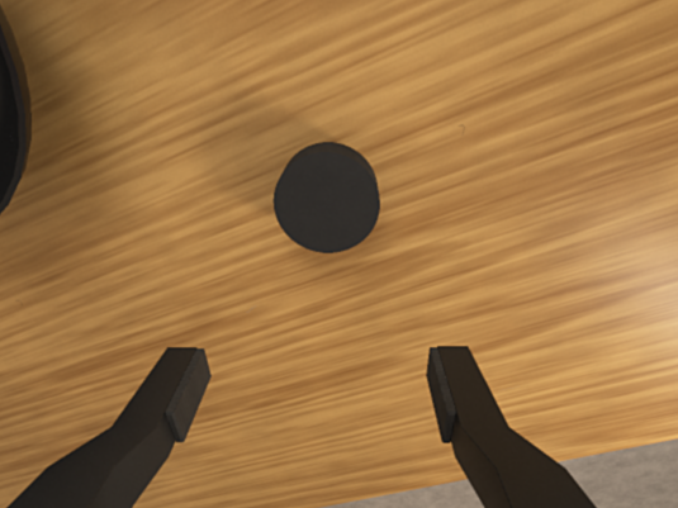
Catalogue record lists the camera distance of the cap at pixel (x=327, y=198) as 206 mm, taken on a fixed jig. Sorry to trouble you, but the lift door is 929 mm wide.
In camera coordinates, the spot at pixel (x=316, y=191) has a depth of 205 mm.
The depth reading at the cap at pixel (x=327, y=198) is 206 mm.
